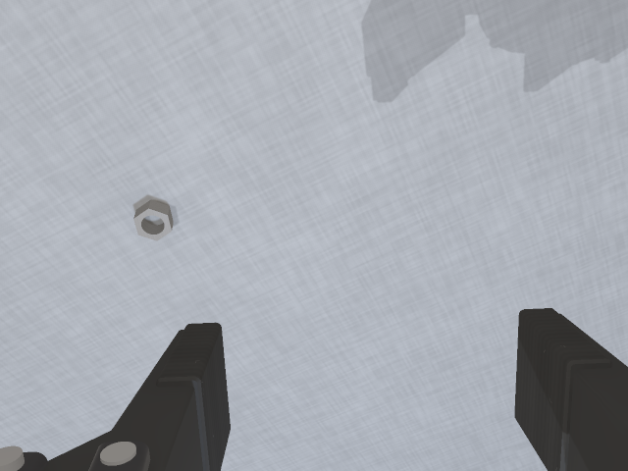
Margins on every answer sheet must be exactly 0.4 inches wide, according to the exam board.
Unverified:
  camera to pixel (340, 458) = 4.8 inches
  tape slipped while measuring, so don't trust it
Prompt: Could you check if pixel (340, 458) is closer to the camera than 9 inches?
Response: no

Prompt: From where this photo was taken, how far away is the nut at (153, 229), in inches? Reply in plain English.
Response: That's 13.4 inches.

